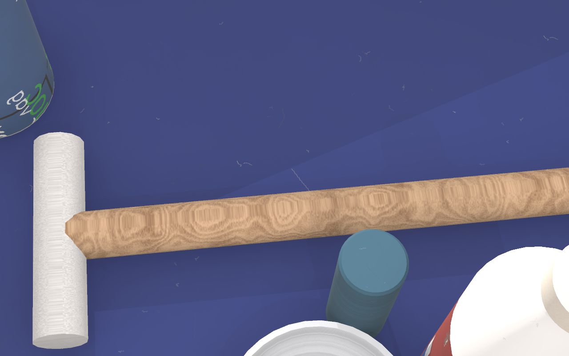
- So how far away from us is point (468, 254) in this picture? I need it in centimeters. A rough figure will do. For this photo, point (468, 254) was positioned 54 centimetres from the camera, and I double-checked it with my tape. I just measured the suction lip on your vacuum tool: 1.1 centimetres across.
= 54
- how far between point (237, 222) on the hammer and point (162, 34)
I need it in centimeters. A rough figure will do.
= 16
